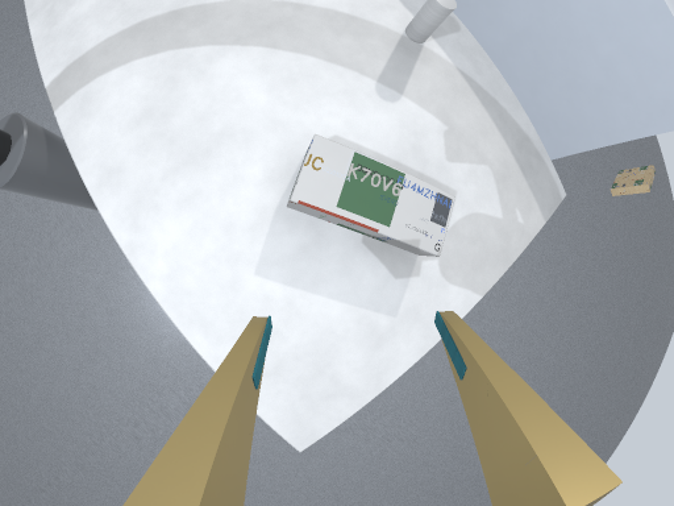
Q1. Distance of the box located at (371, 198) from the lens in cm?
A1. 24.8

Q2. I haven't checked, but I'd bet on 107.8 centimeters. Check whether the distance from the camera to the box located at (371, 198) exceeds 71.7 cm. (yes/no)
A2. no

